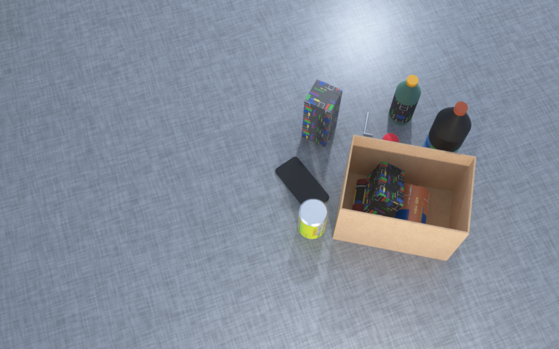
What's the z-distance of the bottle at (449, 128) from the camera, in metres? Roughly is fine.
1.6
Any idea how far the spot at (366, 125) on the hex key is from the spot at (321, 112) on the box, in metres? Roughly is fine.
0.2
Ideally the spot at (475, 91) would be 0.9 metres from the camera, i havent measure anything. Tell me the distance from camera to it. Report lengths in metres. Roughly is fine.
1.9
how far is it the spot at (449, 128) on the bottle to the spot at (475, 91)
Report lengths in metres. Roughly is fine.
0.4
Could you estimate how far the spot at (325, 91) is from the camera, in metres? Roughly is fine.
1.7
